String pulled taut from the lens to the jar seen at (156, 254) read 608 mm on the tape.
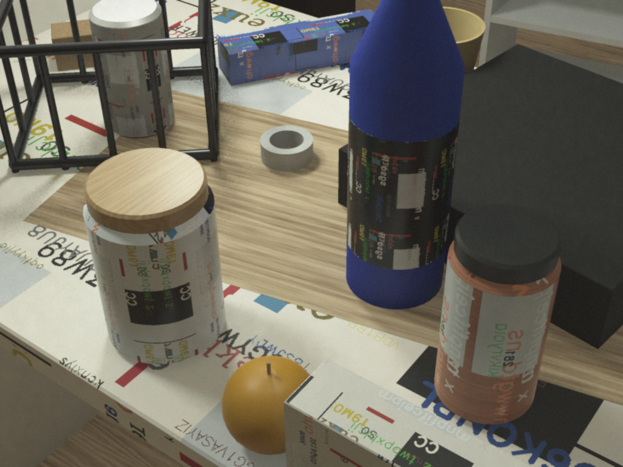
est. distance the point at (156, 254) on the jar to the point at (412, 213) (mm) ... 189
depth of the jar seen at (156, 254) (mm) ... 608
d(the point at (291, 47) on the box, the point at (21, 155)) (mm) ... 314
